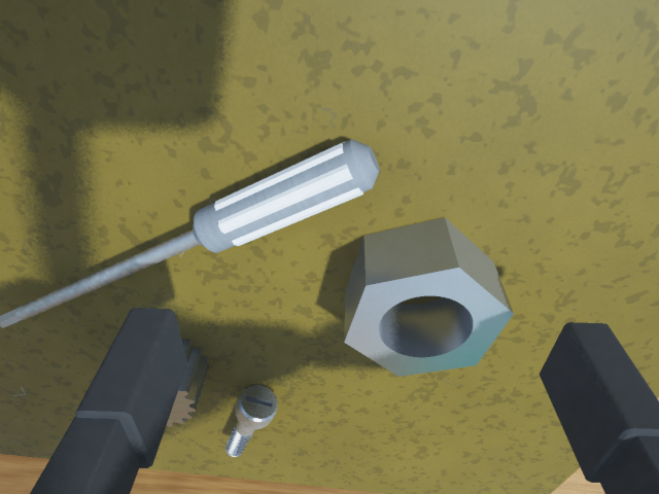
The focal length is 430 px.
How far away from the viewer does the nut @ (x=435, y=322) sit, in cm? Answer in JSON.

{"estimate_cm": 12.9}

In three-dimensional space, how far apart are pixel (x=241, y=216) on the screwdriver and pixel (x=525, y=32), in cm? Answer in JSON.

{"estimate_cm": 7.2}

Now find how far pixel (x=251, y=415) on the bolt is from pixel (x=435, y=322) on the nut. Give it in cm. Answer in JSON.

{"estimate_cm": 7.6}

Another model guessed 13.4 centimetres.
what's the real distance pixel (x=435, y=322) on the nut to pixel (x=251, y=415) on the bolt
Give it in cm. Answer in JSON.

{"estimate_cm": 7.6}

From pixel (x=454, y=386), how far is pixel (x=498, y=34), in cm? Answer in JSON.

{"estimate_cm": 12.3}

